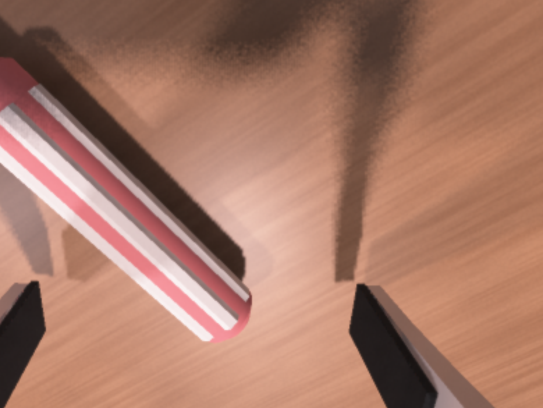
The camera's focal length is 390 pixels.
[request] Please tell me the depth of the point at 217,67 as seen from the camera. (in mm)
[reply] approx. 78 millimetres
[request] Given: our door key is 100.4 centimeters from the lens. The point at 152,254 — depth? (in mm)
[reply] approx. 76 millimetres
